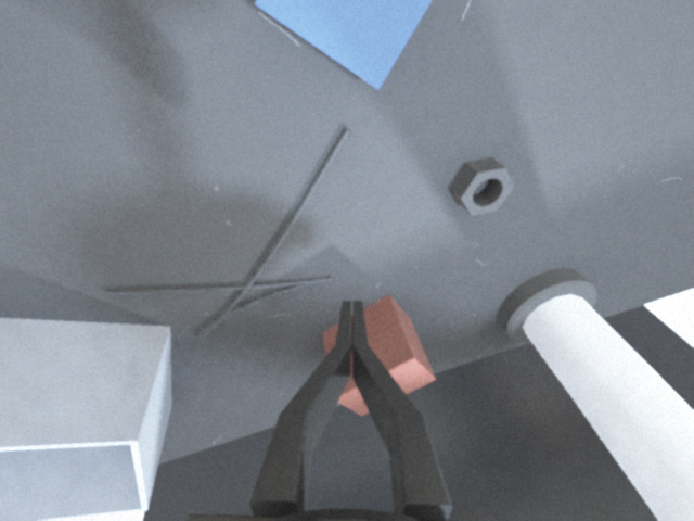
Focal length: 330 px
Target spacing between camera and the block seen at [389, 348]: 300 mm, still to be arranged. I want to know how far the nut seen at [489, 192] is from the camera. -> approx. 230 mm
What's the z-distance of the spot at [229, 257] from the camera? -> approx. 234 mm
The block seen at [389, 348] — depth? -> approx. 254 mm
